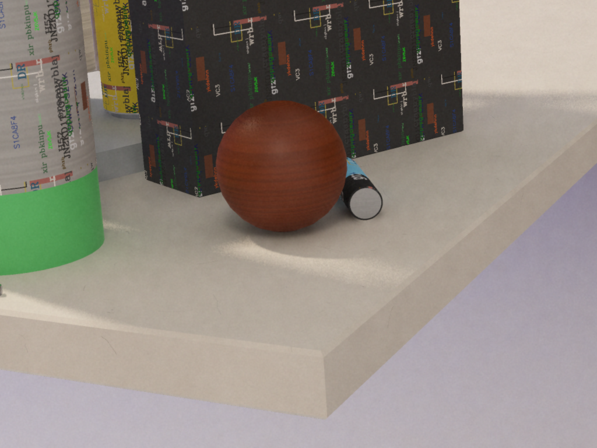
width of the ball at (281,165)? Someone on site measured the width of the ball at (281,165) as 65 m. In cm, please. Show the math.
65 m can't be right, so I'll go by the picture.
Depth: about 69.4 cm
Opposite edges: (235, 212), (327, 120)
Size in pixels = sqrt((327 - 235)^2 + (212 - 120)^2) = 130 px
Focal length: about 1390 px
True size = depth * size in pixels / focal length = 69.4 * 130 / 1390 = 6.5 cm
